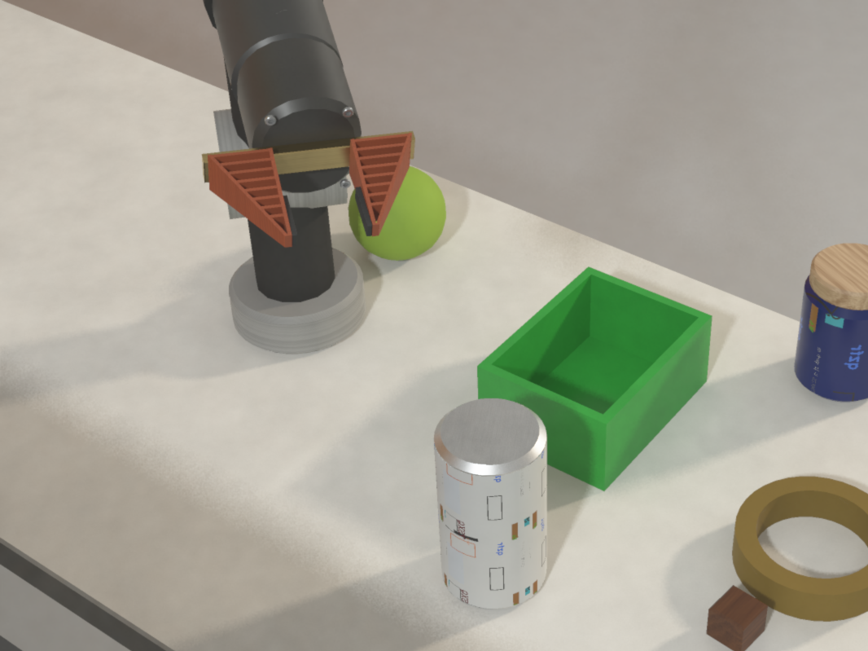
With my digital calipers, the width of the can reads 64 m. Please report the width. About 64mm, going by the photo. Is 64 m a typo?
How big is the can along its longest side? 132mm.
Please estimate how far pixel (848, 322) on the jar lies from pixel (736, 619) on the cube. 243mm.
